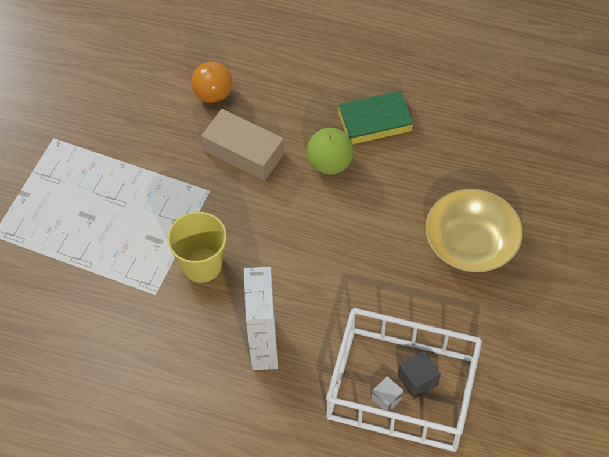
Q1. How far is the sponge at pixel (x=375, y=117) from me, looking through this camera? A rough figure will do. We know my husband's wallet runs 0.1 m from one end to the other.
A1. 1.9 m

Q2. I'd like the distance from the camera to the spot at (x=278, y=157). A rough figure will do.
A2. 1.9 m

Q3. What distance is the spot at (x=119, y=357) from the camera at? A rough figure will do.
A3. 1.7 m

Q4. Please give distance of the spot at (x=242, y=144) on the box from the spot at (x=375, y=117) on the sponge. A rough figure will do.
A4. 0.2 m

